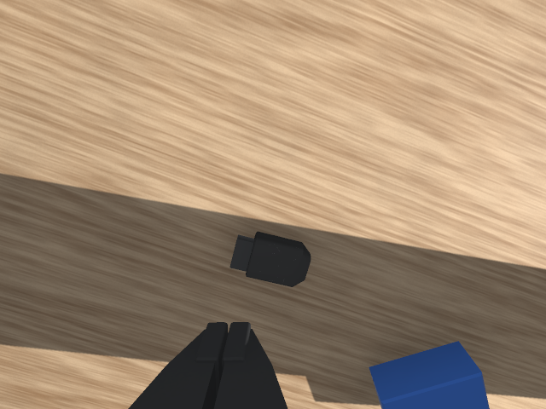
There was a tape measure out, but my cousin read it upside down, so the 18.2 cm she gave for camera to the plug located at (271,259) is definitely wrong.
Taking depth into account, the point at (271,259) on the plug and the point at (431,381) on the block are 11.8 cm apart.
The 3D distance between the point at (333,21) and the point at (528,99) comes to 11.3 cm.
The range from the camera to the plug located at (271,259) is 21.3 cm.
